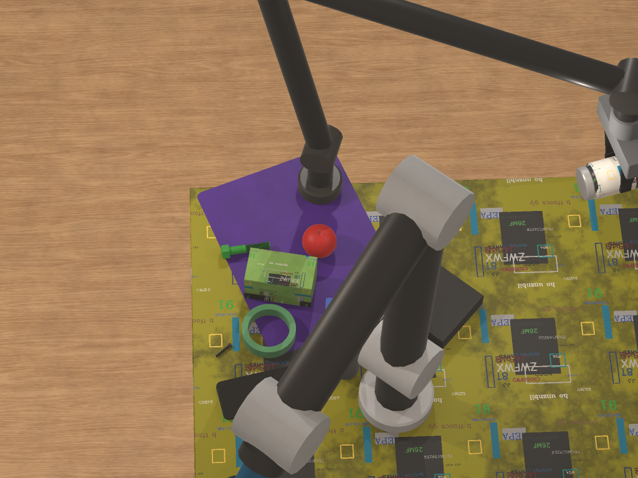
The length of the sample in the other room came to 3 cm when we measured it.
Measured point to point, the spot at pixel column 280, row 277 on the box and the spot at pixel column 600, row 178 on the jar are 61 cm apart.
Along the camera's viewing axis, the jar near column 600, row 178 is 348 cm out.
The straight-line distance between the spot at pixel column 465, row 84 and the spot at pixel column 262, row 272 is 150 cm.
